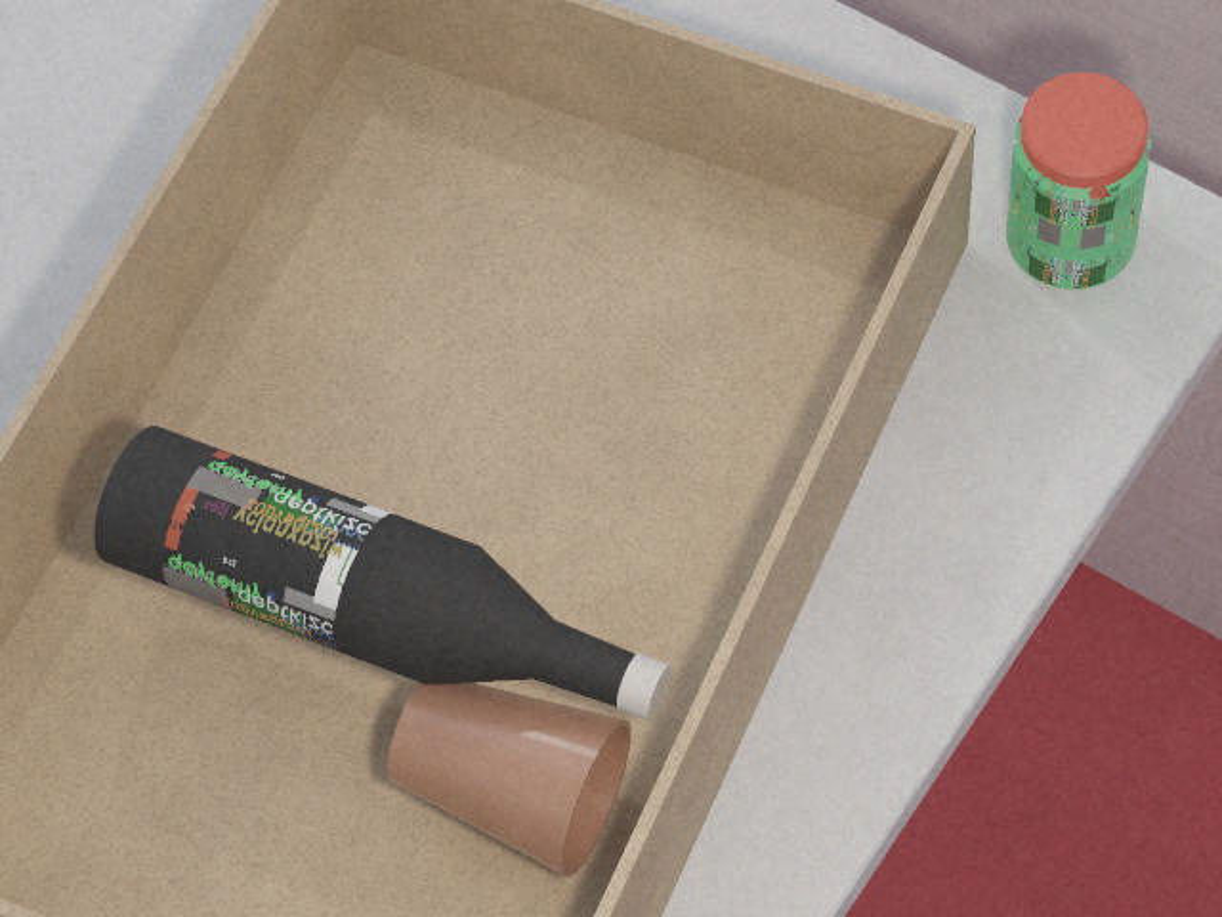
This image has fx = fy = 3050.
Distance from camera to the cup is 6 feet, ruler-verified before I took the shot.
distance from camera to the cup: 6 feet
